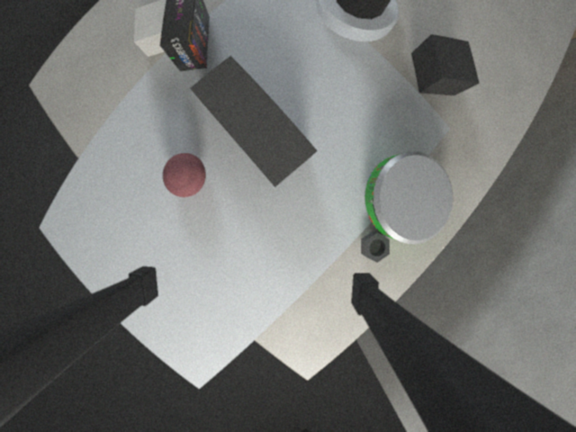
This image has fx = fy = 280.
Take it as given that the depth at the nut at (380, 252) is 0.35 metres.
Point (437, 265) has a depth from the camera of 0.92 metres.
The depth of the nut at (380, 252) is 0.35 metres.
